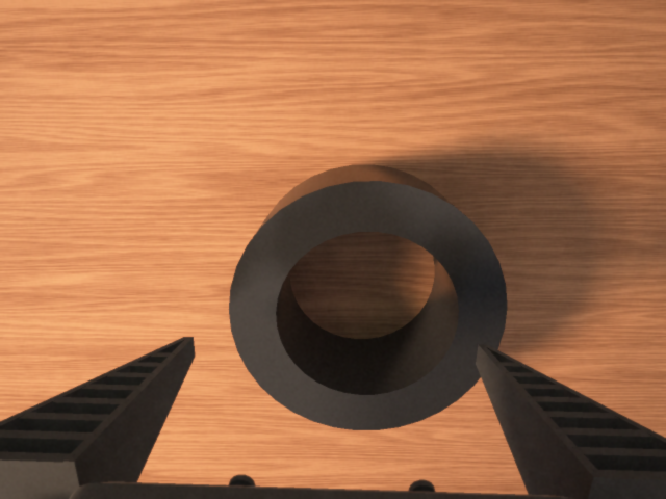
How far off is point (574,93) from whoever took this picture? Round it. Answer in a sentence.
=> Point (574,93) has a depth from the camera of 7 in.
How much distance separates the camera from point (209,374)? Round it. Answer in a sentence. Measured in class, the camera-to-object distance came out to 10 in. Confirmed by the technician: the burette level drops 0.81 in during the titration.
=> Measured from the camera, point (209,374) is 10 in away.
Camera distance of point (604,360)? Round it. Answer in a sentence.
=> Point (604,360) has a depth from the camera of 10 in.
